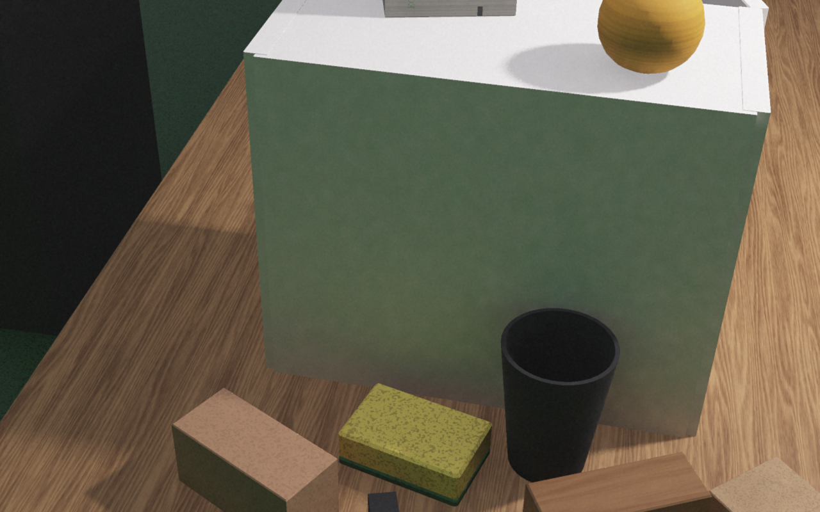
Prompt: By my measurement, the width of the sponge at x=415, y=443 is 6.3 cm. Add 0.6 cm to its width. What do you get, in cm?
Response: 6.9 cm.

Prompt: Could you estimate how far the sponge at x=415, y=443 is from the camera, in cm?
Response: Approximately 77.4 cm.

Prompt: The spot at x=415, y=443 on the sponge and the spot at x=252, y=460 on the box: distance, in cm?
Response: Approximately 11.4 cm.

